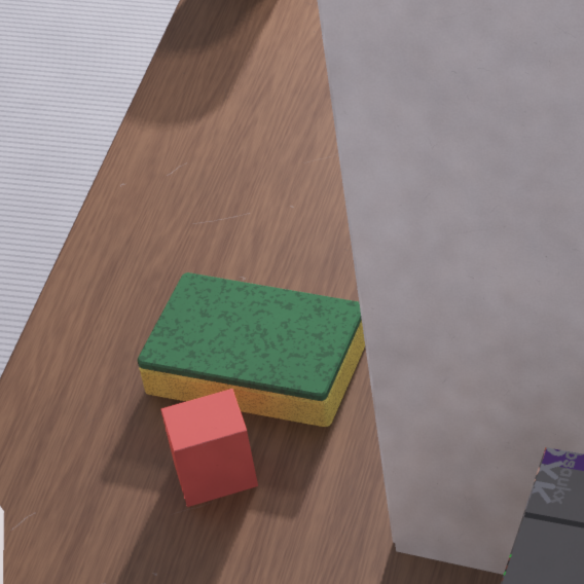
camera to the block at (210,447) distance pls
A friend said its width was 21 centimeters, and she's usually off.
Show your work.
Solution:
Real span ≈ 3.8 cm
Endpoints: (172, 458), (246, 437)
Span in pixels = √((246 - 172)² + (458 - 437)²) = 77 px
Focal length ≈ 2110 px
Depth = focal length × real span / span in pixels = 2110 × 3.8 / 77 = 104.1 cm
